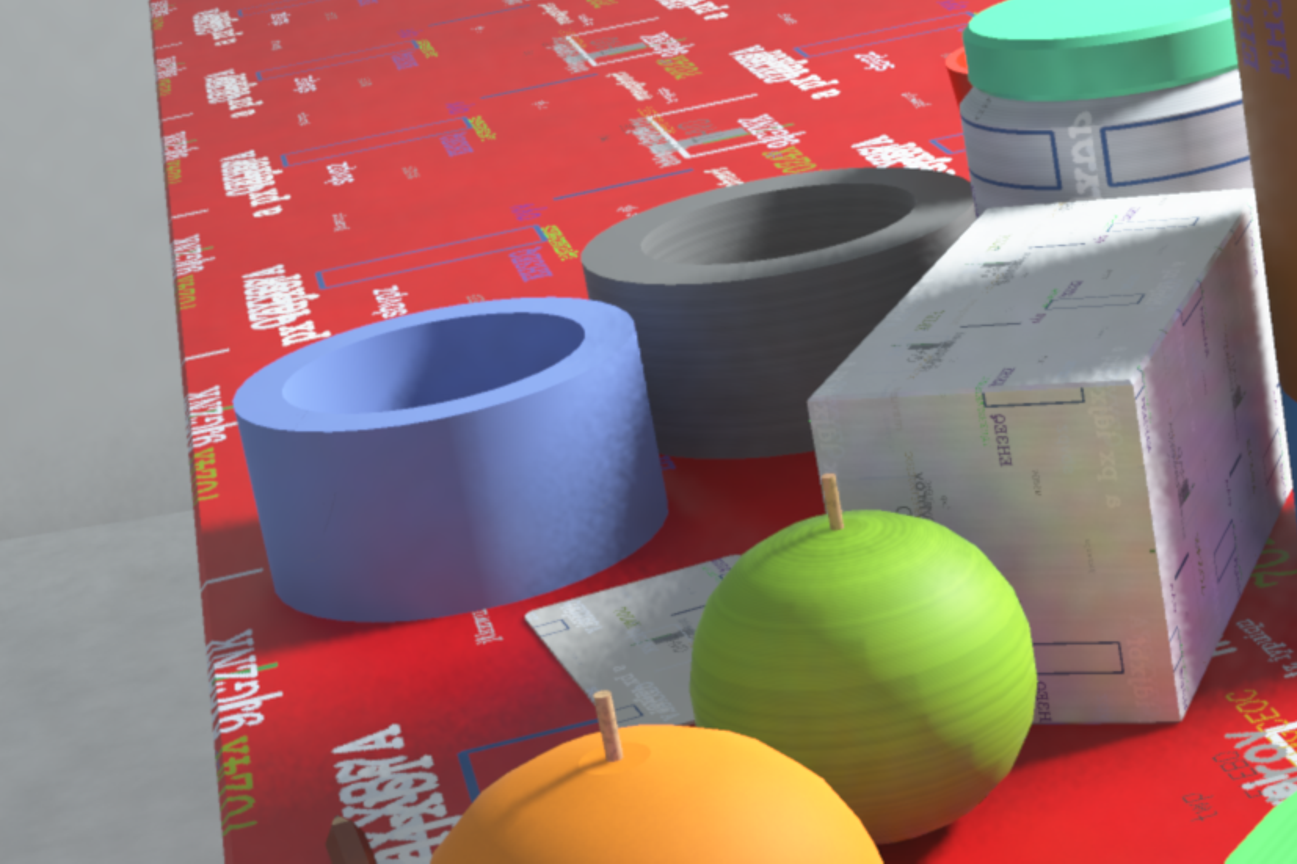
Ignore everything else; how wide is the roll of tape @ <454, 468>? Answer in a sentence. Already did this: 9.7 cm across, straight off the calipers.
The width across the roll of tape @ <454, 468> works out to 9.7 cm.
